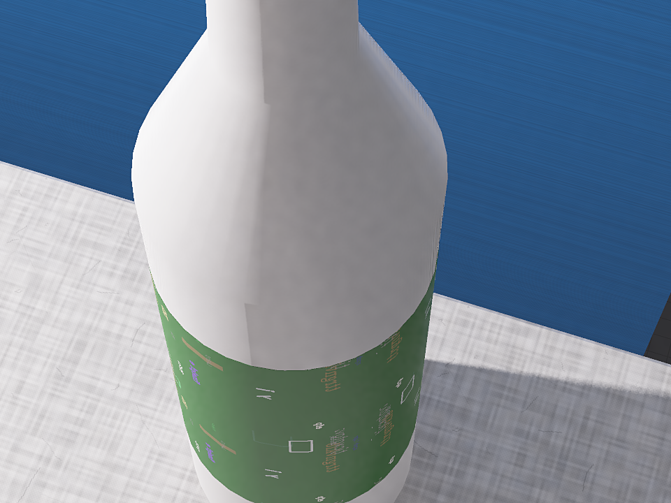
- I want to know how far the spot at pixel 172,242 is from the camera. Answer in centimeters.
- 36 cm
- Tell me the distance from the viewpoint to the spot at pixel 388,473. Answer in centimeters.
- 49.2 cm
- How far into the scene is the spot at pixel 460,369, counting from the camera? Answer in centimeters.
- 55.3 cm
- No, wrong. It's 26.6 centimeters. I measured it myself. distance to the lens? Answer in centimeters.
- 26.6 cm
